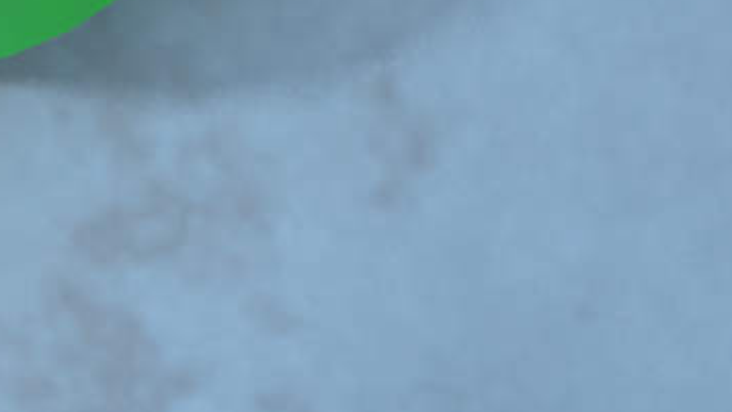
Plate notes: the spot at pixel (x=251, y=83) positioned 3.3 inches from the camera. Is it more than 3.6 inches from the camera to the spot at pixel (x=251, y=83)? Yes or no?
no

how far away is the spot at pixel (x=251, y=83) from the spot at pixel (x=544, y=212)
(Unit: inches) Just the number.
1.3

